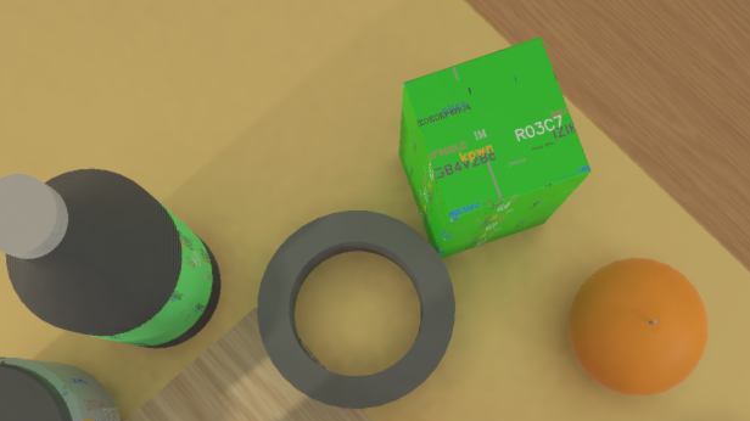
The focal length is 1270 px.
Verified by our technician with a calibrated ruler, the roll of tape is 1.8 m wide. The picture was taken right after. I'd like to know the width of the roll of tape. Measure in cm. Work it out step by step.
1.8 m can't be right, so I'll go by the picture.
Distance from the camera ≈ 71.6 cm
Edges: (257, 309), (454, 309)
Size in the image = 454 - 257 = 197 px
Real size = distance from the camera · size in the image / focal length = 71.6 · 197 / 1270 = 11.1 cm
